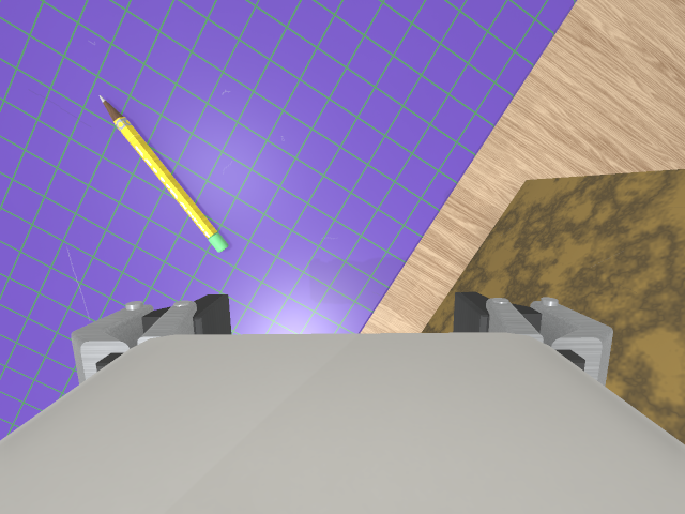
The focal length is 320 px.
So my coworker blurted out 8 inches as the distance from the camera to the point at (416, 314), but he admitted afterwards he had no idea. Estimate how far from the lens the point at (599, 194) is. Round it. 23 inches.
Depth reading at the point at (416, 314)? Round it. 35 inches.
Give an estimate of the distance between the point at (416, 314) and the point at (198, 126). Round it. 31 inches.
